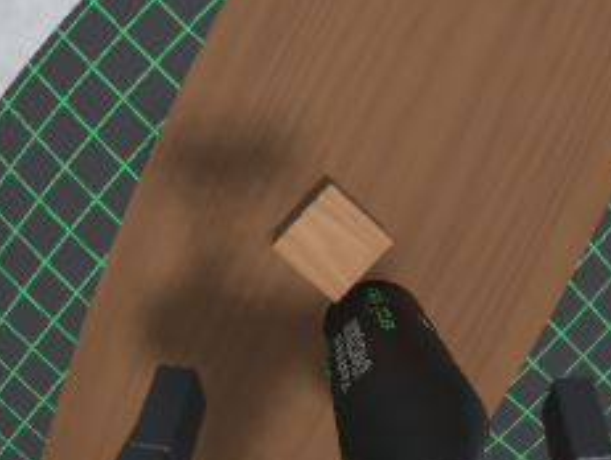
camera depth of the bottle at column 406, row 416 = 22cm
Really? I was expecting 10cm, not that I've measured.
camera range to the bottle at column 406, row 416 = 22cm
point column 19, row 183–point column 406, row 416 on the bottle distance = 29cm
